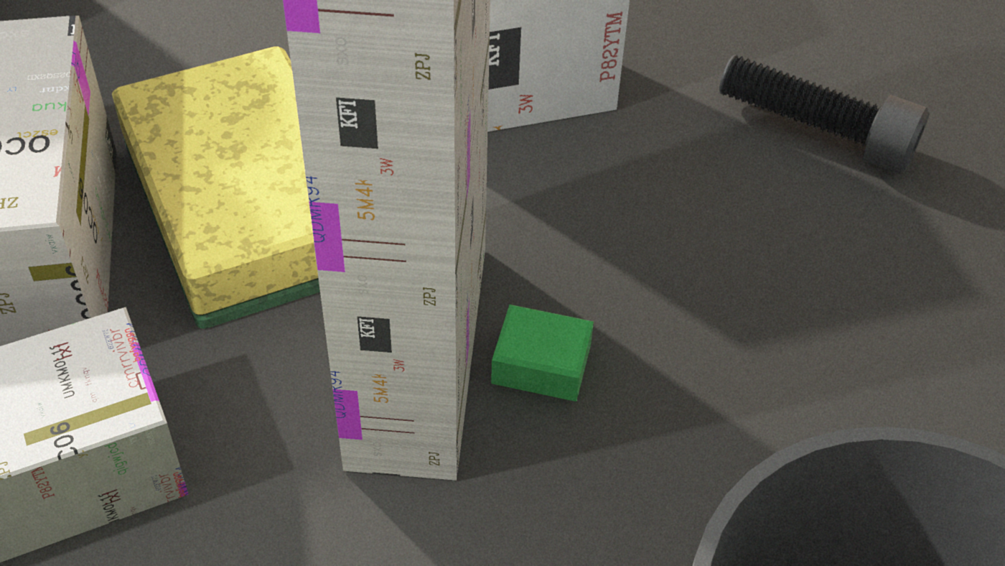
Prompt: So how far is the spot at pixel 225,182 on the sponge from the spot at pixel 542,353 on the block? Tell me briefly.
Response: About 0.12 metres, straight-line.

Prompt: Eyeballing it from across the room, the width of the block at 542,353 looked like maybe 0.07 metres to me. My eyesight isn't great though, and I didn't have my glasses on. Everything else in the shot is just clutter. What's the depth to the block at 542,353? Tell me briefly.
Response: It's roughly 0.38 metres from the lens.

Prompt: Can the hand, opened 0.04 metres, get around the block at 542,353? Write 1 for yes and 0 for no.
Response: 1

